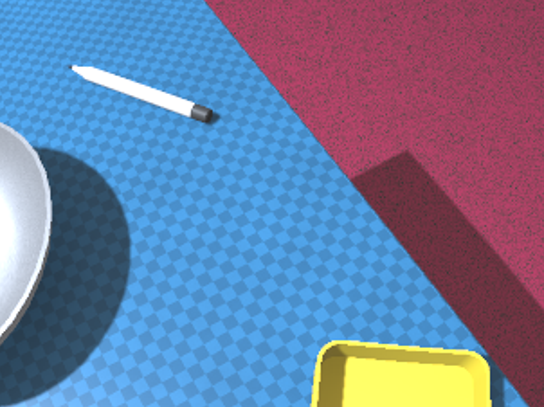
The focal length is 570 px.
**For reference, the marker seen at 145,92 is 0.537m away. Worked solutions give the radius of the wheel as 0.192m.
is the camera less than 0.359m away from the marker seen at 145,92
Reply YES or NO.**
NO

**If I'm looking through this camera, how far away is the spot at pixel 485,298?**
about 1.492m

